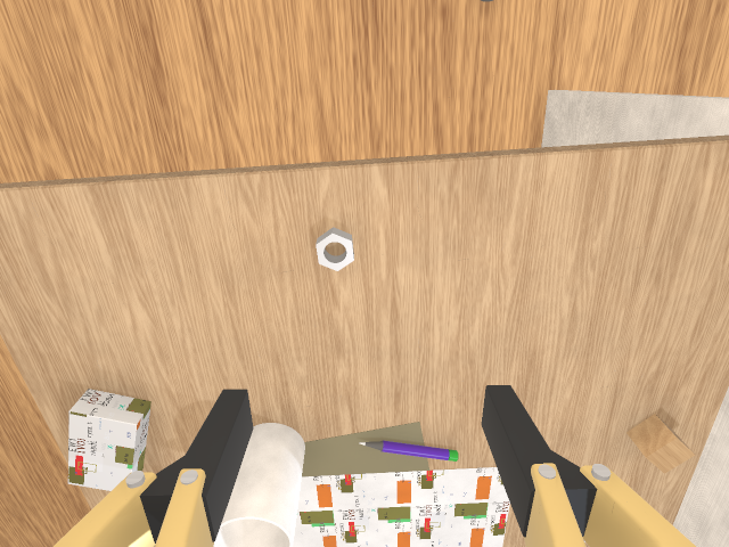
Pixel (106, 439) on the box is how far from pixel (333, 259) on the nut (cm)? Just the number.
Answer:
31
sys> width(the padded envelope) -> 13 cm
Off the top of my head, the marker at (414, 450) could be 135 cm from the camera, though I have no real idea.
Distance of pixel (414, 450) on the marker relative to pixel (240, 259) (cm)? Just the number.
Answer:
30
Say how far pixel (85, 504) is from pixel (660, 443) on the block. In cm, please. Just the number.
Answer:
216
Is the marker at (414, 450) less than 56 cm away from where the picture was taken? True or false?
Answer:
True
